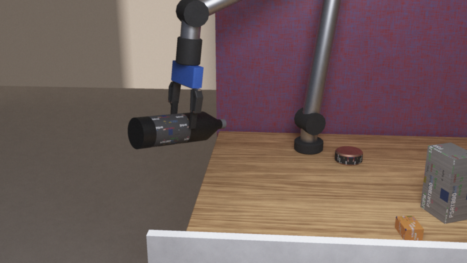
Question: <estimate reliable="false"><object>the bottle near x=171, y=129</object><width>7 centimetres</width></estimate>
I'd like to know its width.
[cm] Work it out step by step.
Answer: Distance: about 151.9 cm
Endpoints: (175, 113), (178, 143)
Span in the image = sqrt((178 - 175)^2 + (143 - 113)^2) = 30 px
Focal length: about 530 px
Real span = distance * span in the image / focal length = 151.9 * 30 / 530 = 8.6 cm
